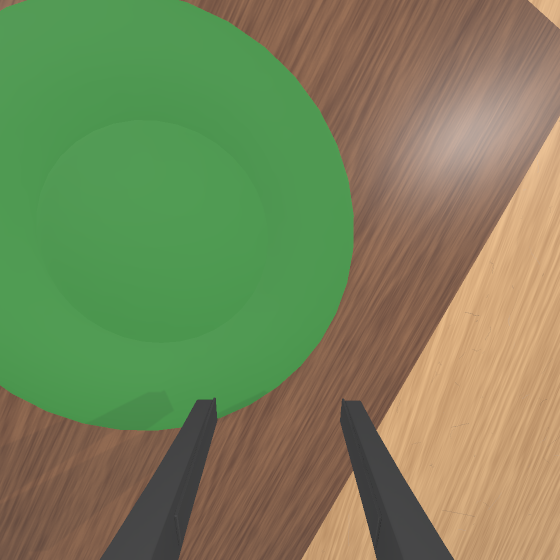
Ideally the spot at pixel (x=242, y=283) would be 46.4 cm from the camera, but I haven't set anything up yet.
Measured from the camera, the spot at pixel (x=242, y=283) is 14.4 cm away.
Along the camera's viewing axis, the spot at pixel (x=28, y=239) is 12.6 cm out.
